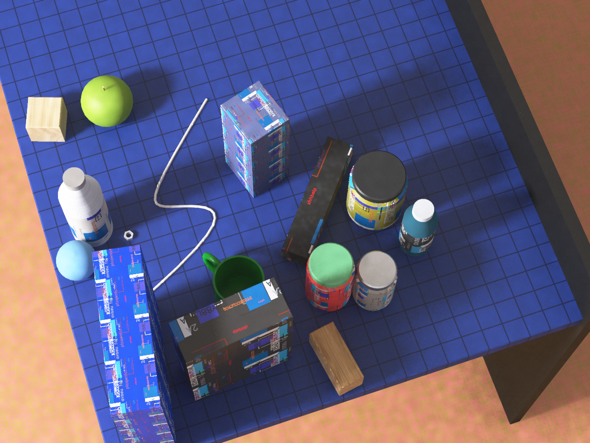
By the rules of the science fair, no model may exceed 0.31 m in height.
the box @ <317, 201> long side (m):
0.2
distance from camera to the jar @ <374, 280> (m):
1.82
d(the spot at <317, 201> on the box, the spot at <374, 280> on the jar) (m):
0.18
